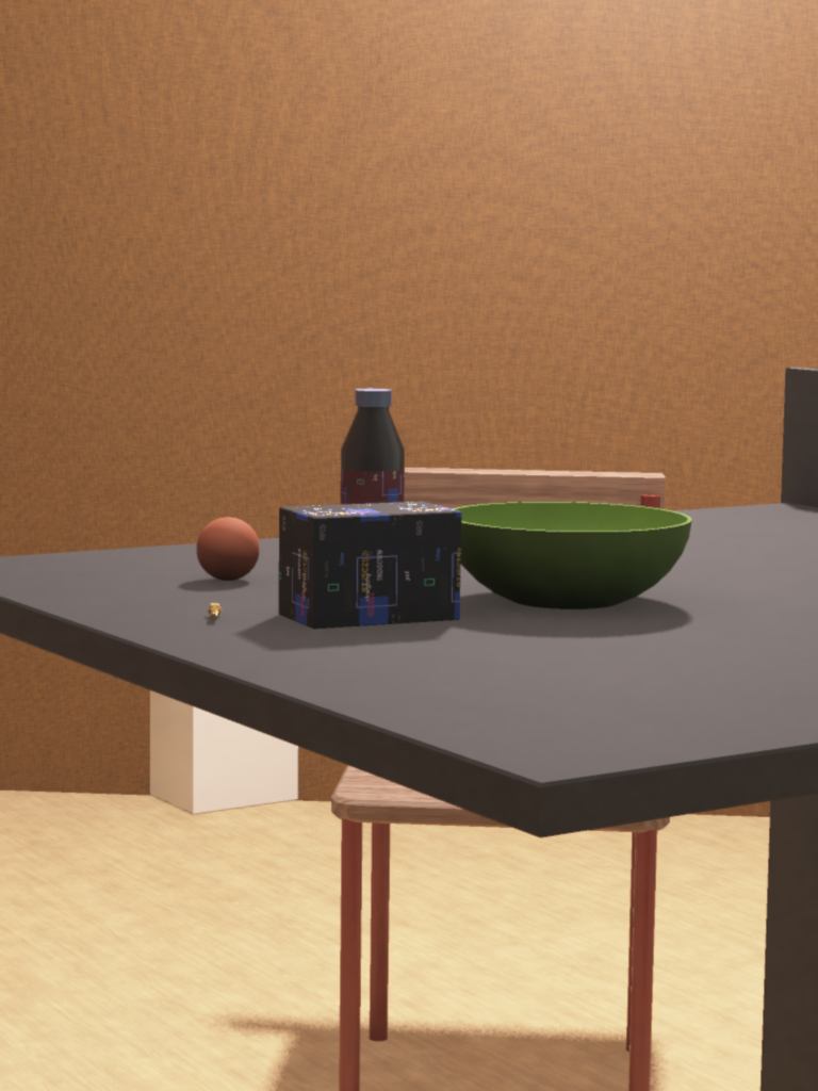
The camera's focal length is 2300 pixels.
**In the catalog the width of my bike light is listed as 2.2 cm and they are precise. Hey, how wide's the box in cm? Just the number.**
9

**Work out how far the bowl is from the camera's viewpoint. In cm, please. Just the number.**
172

